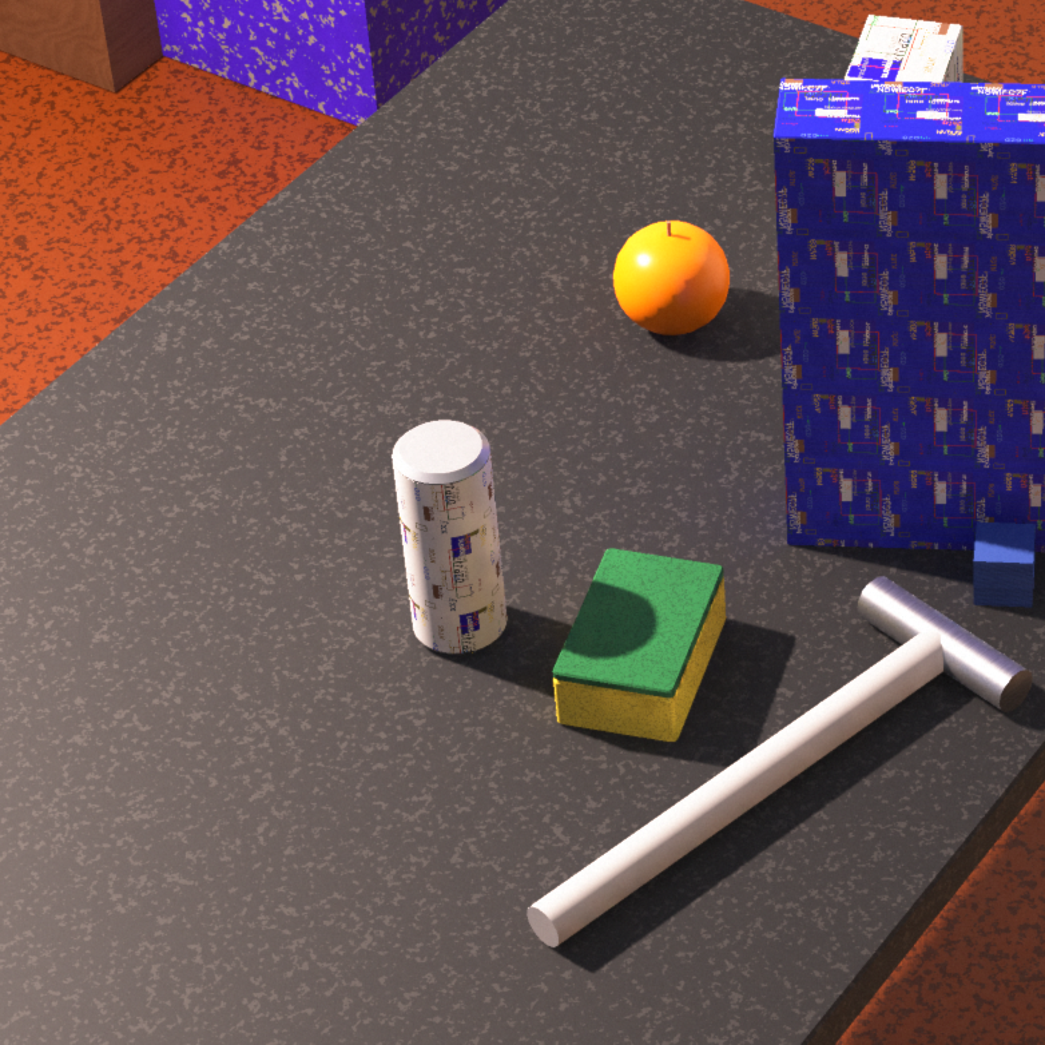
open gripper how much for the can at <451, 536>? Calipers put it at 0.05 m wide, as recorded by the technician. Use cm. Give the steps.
Physical size = 5.0 cm (your figure)
There's nothing to calculate: the width is 5.0 cm.
